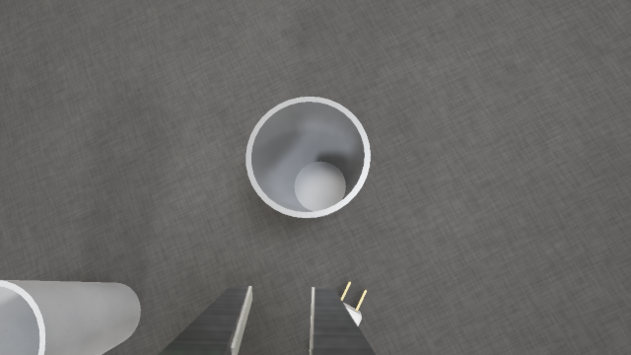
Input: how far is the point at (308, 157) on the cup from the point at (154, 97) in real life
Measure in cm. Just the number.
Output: 15.4
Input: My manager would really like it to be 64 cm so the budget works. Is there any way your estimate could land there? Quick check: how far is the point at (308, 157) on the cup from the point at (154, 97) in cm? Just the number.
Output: 15.4
